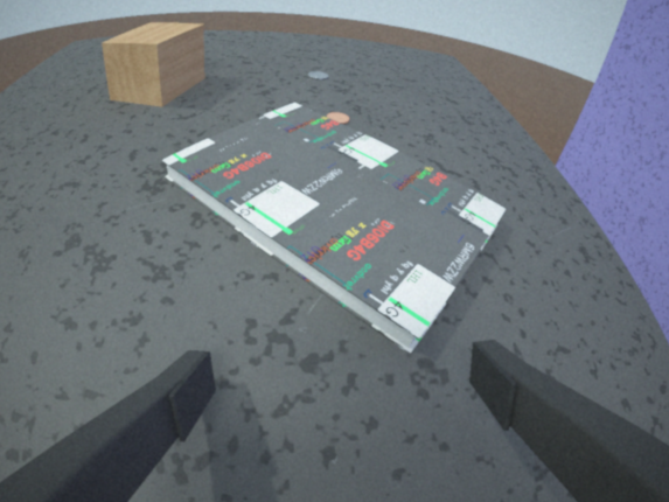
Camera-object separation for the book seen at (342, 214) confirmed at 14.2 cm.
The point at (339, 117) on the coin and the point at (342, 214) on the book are 10 cm apart.
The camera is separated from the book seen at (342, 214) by 14.2 cm.
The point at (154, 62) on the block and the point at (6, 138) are 11.3 cm apart.
